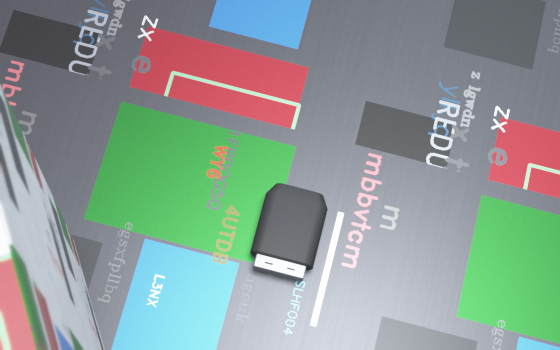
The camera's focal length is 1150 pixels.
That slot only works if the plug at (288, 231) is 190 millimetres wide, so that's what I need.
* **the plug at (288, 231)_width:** 31 millimetres
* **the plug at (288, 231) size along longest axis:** 45 millimetres
